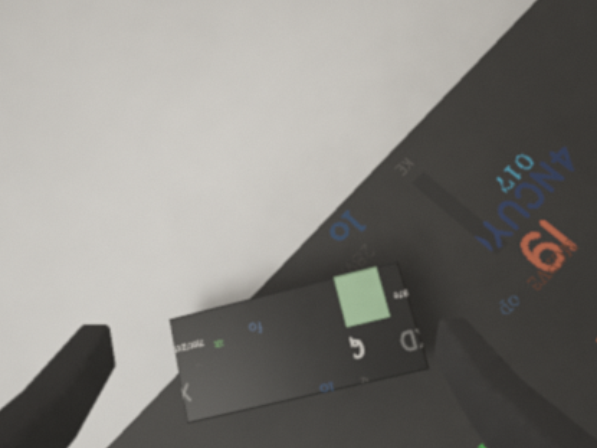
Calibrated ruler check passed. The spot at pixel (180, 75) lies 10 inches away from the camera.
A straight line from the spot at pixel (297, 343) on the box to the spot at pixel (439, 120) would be 5 inches long.
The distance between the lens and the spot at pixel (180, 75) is 10 inches.
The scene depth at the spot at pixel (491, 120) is 9 inches.
